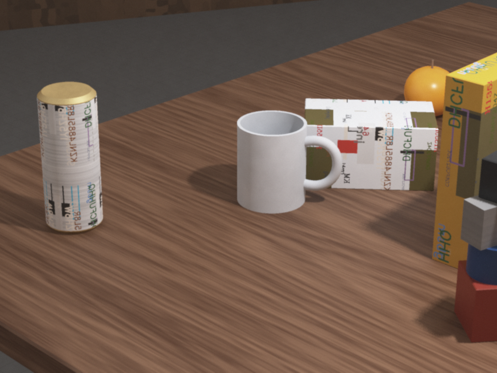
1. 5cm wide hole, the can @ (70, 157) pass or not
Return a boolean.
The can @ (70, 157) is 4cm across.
true
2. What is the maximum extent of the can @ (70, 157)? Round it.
It's 11cm long.
